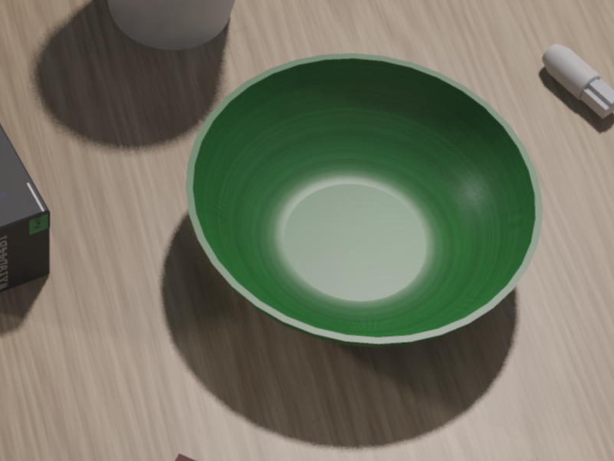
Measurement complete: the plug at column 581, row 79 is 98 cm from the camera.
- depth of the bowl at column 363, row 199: 94 cm.
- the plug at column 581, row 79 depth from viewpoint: 98 cm.
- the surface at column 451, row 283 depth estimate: 91 cm.
